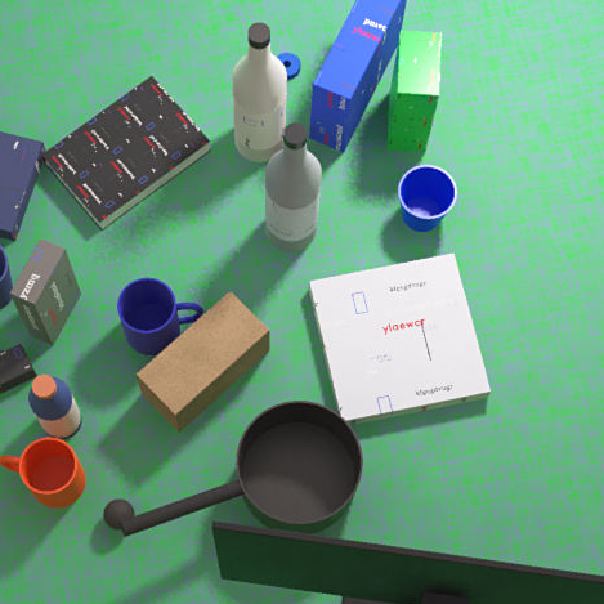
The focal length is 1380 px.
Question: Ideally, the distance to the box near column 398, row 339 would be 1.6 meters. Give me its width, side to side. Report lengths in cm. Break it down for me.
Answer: Depth ≈ 196.2 cm
Edges: (325, 354), (471, 324)
Apparent size = sqrt((471 - 325)^2 + (354 - 324)^2) = 149 px
Actual size = depth * apparent size / focal length = 196.2 * 149 / 1380 = 21.2 cm
